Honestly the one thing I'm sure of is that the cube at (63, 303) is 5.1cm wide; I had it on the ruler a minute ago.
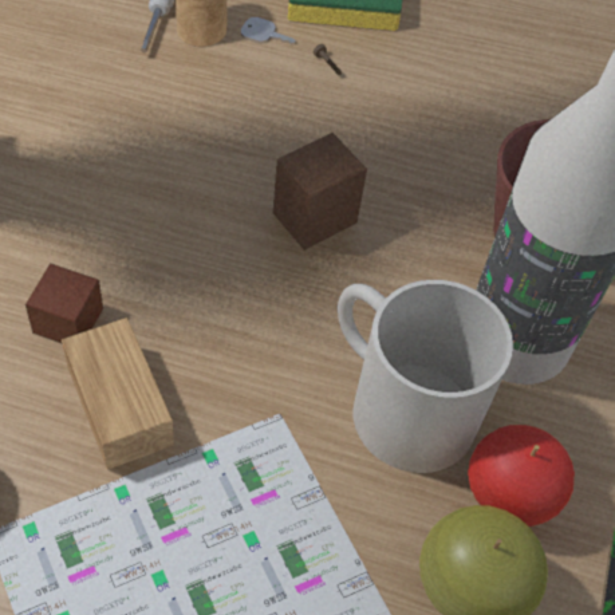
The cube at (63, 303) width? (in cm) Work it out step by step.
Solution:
Physical size ≈ 5.1 cm (as stated)
No estimate is needed, so the answer is 5.1 cm.
